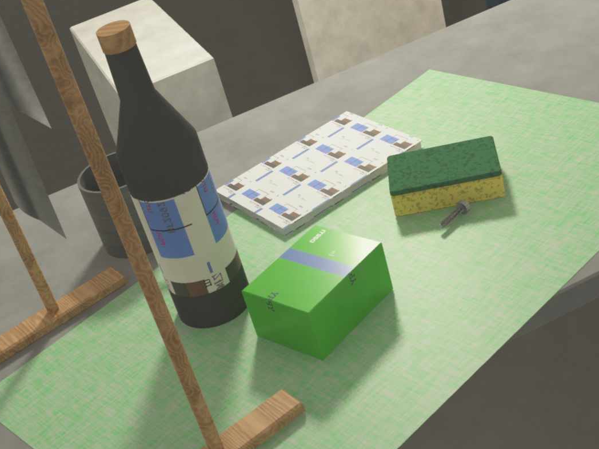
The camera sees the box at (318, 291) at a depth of 92.1 centimetres.
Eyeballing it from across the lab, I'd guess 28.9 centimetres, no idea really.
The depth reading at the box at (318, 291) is 92.1 centimetres.
